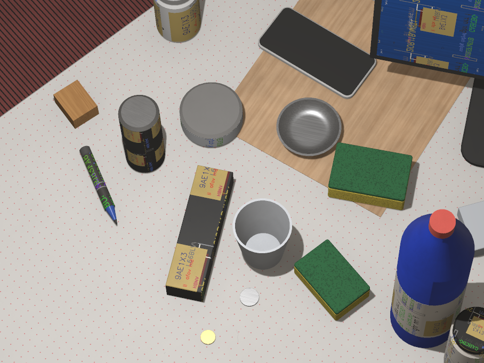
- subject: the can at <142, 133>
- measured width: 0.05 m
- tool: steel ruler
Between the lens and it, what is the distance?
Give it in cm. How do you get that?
Real size = 5.0 cm (your figure)
Opposite edges: (122, 137), (161, 130)
Size in pixels = sqrt((161 - 122)^2 + (137 - 130)^2) = 40 px
Focal length: about 1830 px
Distance from the camera = focal length * real size / size in pixels = 1830 * 5.0 / 40 = 228.8 cm
